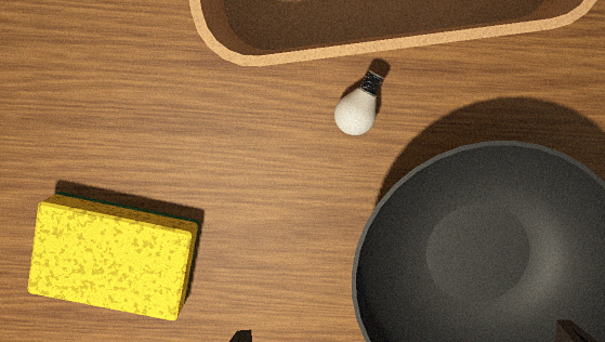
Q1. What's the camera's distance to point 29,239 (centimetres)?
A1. about 46.8 centimetres

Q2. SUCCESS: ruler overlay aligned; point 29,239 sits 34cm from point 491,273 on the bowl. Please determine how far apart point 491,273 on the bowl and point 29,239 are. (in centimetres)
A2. 34 centimetres

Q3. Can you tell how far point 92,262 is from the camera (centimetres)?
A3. about 44.3 centimetres

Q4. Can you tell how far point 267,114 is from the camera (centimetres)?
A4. about 44.2 centimetres

